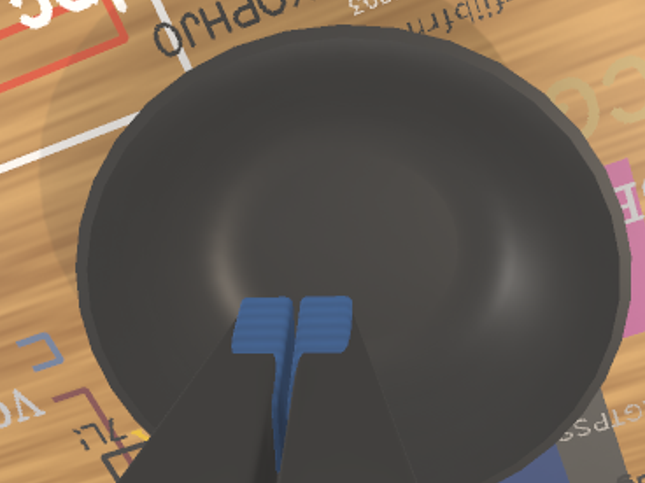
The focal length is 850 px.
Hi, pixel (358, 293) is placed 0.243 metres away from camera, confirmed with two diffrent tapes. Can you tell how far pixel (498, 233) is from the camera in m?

0.23 metres

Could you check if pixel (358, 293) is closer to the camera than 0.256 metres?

yep

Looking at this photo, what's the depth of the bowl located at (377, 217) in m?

0.233 metres

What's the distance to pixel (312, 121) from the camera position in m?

0.221 metres

